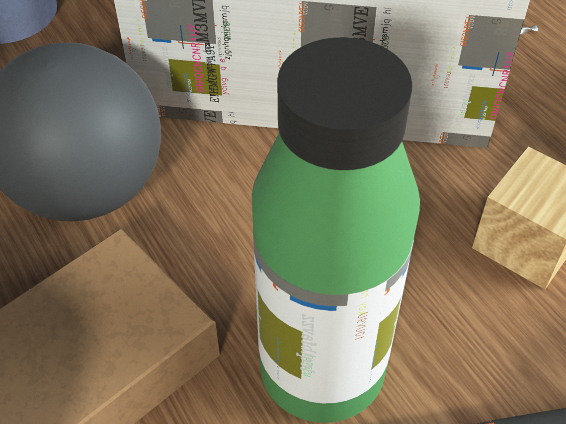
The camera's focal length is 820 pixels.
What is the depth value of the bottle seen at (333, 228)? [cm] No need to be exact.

approximately 19 centimetres

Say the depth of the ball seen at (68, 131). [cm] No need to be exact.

approximately 28 centimetres

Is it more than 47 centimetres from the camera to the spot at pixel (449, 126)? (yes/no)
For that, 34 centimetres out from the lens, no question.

no

